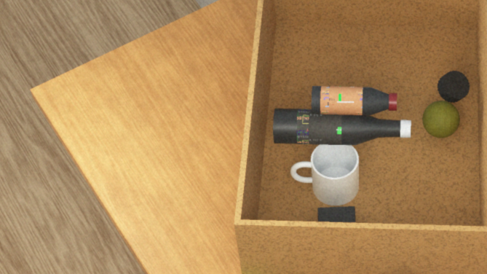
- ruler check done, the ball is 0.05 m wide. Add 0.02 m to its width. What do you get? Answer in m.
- 0.07 m
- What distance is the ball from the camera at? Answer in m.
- About 1.78 m
